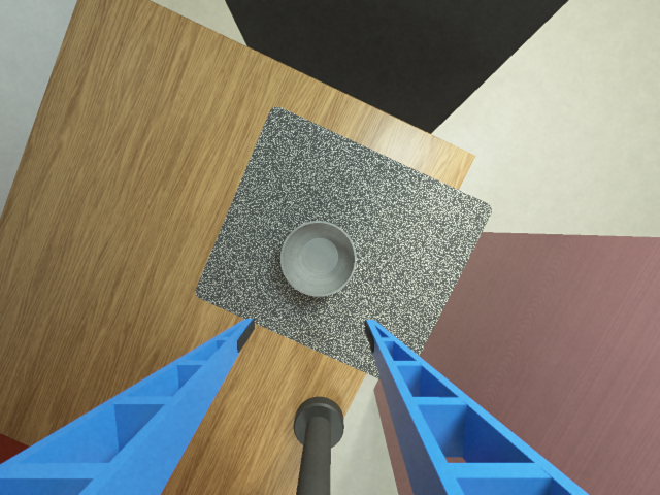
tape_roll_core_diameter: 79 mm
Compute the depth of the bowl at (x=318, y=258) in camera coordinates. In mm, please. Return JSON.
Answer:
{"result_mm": 442}
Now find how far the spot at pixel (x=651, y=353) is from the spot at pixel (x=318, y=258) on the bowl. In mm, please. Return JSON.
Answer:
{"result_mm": 523}
